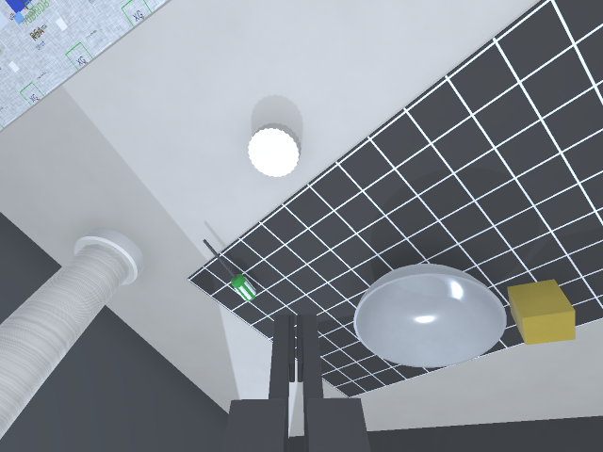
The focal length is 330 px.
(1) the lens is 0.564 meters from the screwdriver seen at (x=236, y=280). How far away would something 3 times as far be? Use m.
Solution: 1.692
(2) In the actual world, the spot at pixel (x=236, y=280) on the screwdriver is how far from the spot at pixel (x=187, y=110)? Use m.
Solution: 0.282
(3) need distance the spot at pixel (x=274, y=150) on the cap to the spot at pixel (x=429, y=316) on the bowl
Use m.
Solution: 0.386
